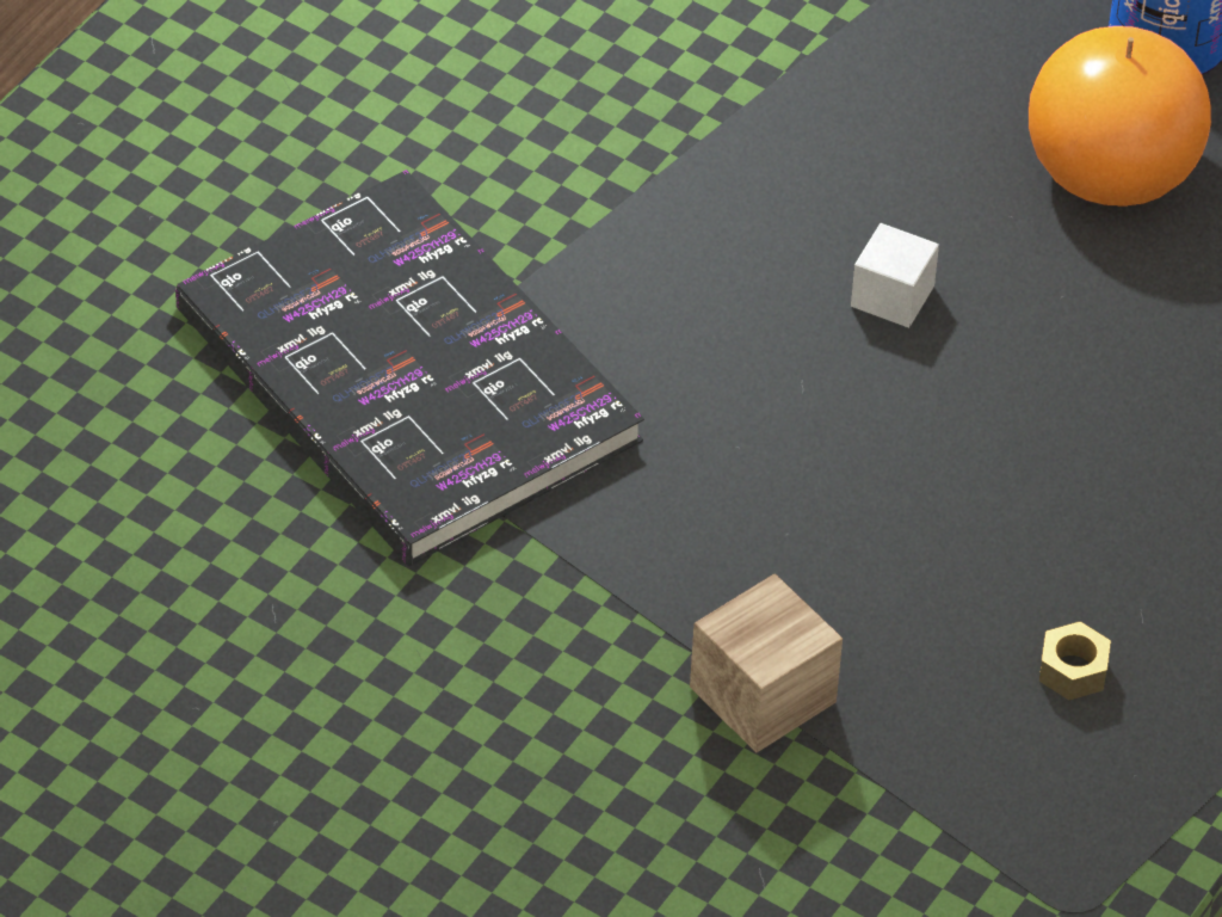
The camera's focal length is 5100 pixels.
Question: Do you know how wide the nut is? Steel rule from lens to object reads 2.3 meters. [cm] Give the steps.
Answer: Depth = 230.0 cm (given)
Edge pixels: (1043, 656), (1106, 665)
Span in pixels = sqrt((1106 - 1043)^2 + (665 - 656)^2) = 64 px
Actual span = depth * span in pixels / focal length = 230.0 * 64 / 5100 = 2.9 cm
